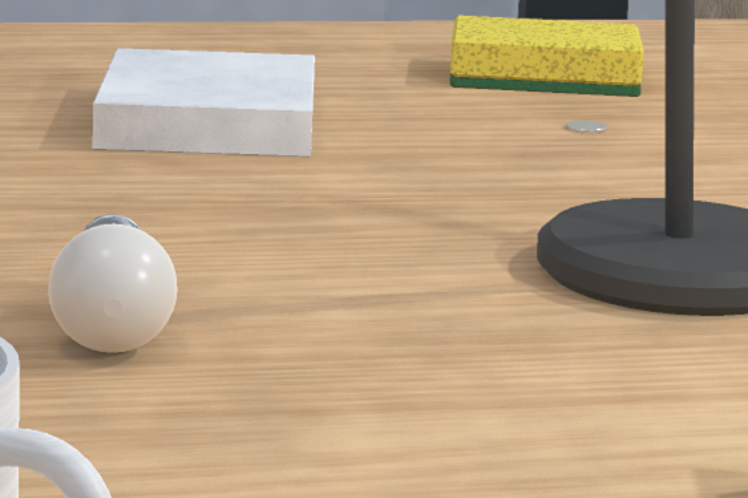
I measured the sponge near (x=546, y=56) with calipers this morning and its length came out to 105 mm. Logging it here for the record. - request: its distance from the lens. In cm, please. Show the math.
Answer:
True size ≈ 10.5 cm (from the question)
Opposite edges: (452, 51), (642, 60)
Apparent size = sqrt((642 - 452)^2 + (60 - 51)^2) = 190 px
Focal length ≈ 2390 px
Depth = focal length * true size / apparent size = 2390 * 10.5 / 190 = 132.1 cm
